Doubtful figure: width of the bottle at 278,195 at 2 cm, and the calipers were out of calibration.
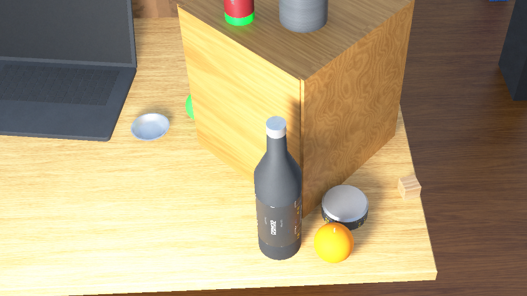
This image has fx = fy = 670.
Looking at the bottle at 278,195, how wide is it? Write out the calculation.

Depth ≈ 104.3 cm
Opposite edges: (255, 188), (301, 188)
Apparent size = 301 - 255 = 46 px
Actual size = depth · apparent size / focal length = 104.3 · 46 / 670 = 7.2 cm
